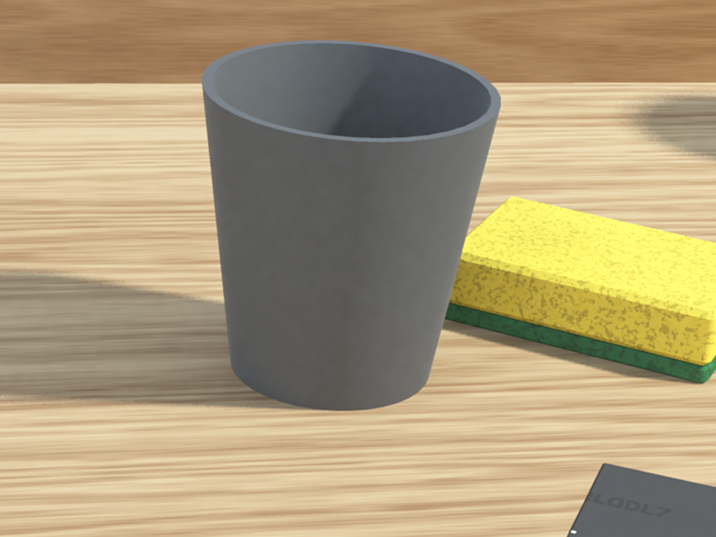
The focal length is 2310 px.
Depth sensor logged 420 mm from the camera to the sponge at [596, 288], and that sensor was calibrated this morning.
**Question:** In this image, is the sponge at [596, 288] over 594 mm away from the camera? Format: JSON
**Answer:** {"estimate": false}

